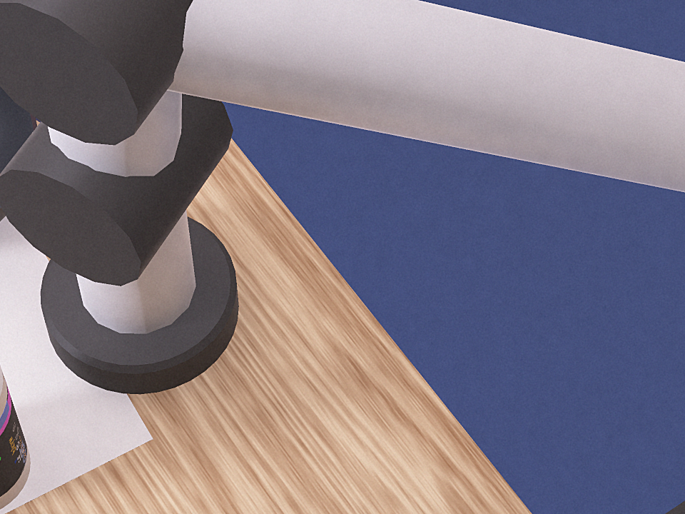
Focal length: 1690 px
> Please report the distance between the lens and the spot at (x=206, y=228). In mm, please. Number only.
1139
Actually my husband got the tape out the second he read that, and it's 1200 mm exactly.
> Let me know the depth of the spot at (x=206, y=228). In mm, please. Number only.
1200
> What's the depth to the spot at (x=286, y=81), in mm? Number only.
929
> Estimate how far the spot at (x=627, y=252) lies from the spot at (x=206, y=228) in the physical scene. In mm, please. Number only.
1271
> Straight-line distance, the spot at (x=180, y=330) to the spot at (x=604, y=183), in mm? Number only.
1384
